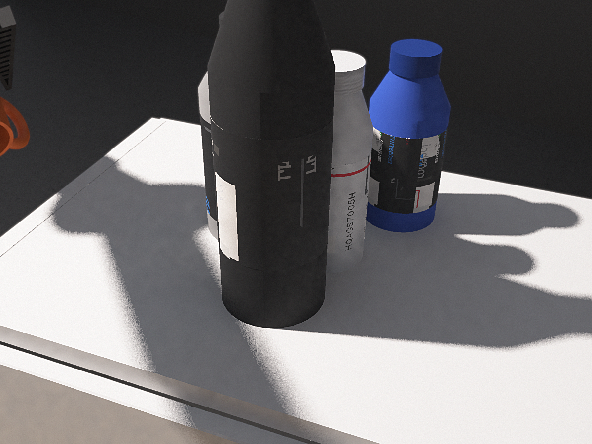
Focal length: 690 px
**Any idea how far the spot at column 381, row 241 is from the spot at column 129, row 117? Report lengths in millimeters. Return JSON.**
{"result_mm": 2821}

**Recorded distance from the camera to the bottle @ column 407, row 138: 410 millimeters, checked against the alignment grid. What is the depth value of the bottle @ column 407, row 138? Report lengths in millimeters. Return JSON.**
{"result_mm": 410}

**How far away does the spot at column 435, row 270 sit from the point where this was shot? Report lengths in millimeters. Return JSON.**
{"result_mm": 416}

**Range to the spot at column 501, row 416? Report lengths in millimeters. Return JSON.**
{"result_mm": 325}

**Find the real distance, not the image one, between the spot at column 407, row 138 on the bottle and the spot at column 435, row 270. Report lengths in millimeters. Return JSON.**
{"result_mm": 81}

